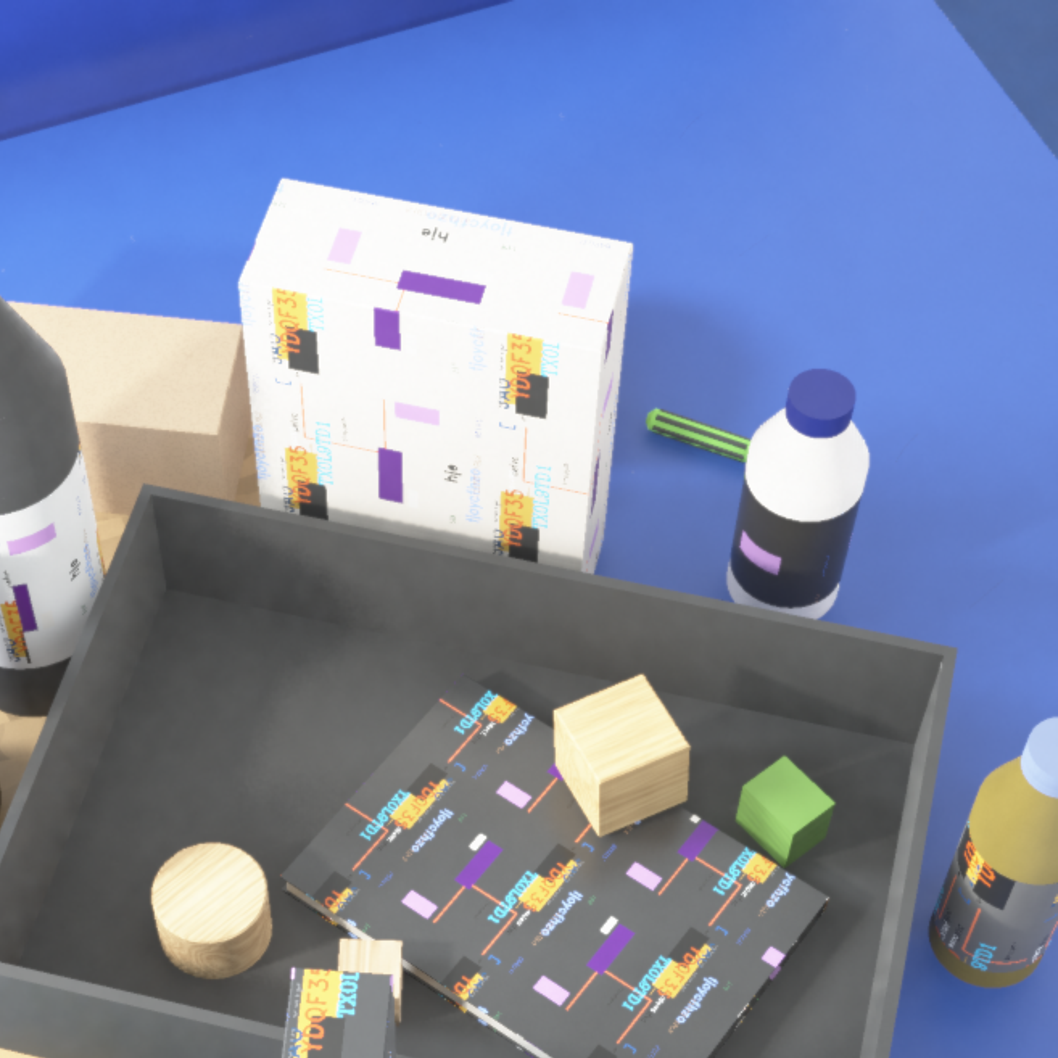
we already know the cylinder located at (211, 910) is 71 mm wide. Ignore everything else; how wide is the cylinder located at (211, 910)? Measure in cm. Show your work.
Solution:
Actual span = 7.1 cm (as stated)
So the width is 7.1 cm.
